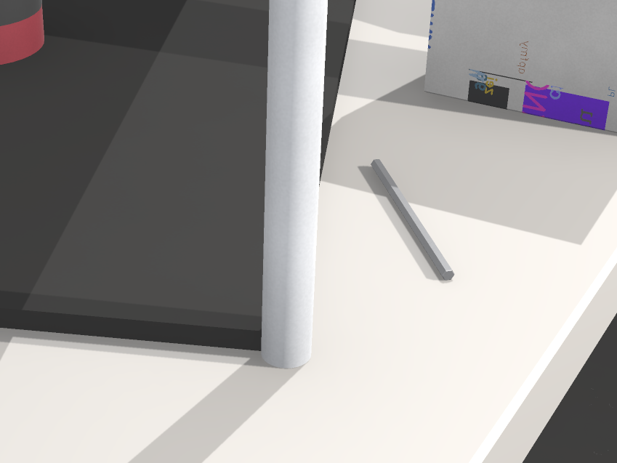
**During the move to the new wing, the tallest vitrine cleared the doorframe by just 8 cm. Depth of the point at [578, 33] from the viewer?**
Seen from the camera, the point at [578, 33] lies at a depth of 44.9 cm.

